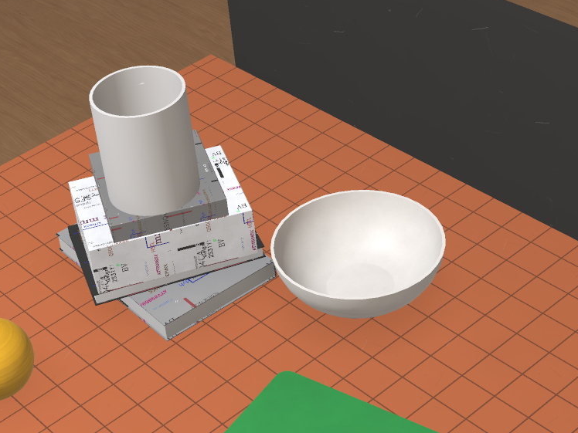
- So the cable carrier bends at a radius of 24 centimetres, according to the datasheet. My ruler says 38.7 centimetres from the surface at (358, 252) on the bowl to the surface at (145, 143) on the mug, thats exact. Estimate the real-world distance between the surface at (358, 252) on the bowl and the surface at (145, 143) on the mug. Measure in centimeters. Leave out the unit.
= 38.7
